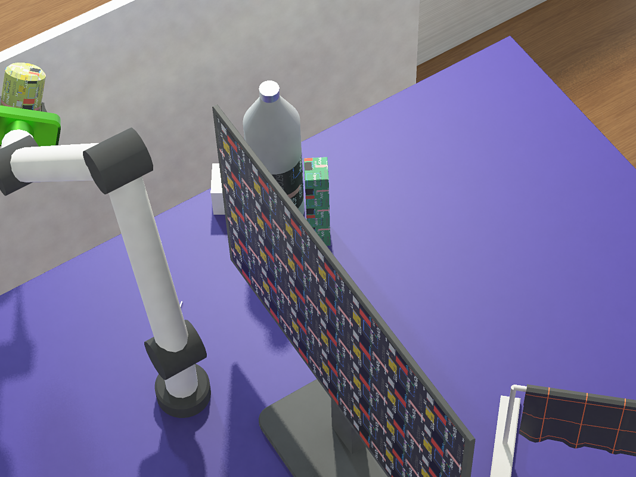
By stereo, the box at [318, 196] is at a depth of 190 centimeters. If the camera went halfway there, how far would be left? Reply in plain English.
It works out to 95 centimeters.
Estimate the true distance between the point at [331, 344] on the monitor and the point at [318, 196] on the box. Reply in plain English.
I get 30 centimeters.
